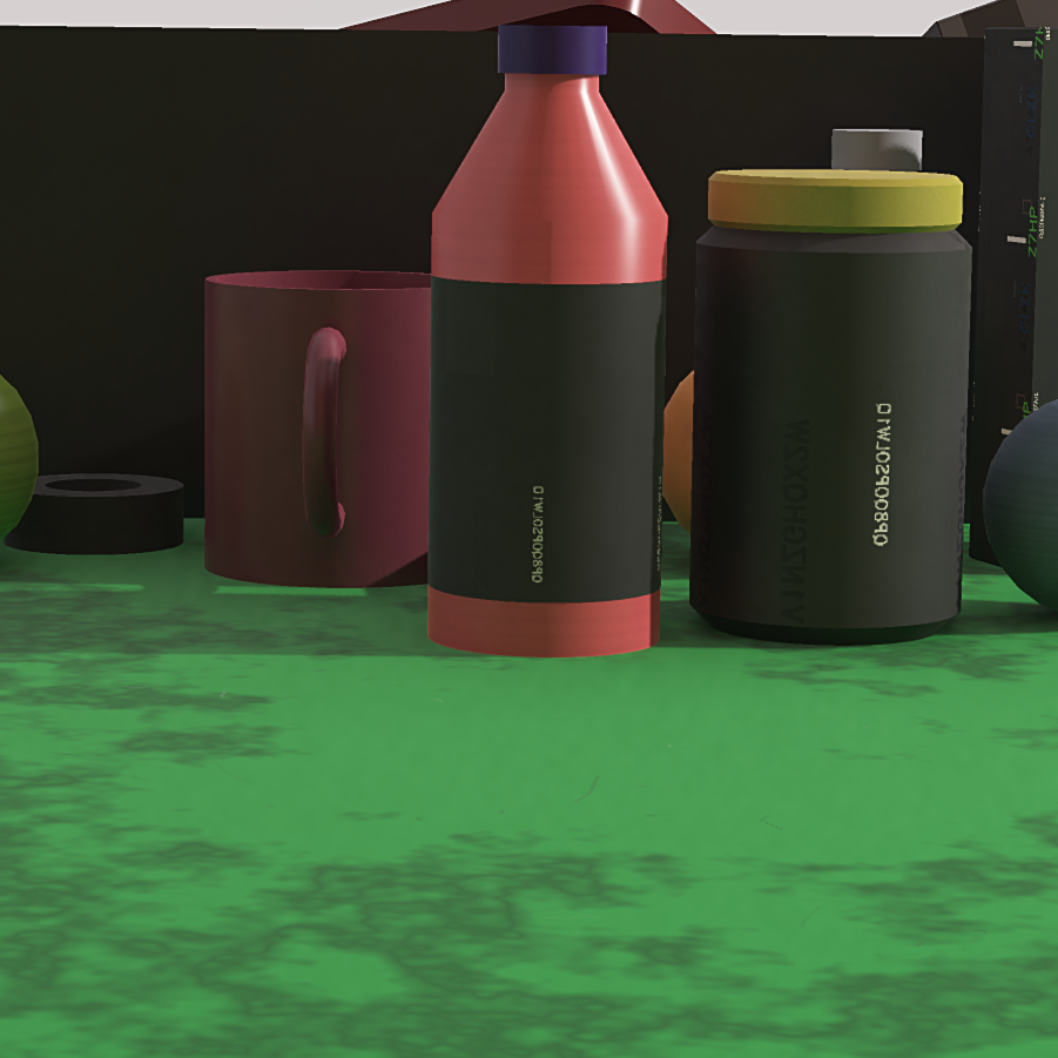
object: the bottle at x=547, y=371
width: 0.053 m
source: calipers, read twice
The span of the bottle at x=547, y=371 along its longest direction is 0.14 m.
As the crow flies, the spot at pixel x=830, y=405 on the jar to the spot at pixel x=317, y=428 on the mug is 0.128 m.
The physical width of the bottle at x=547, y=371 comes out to 0.053 m.
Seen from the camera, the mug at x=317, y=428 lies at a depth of 0.818 m.
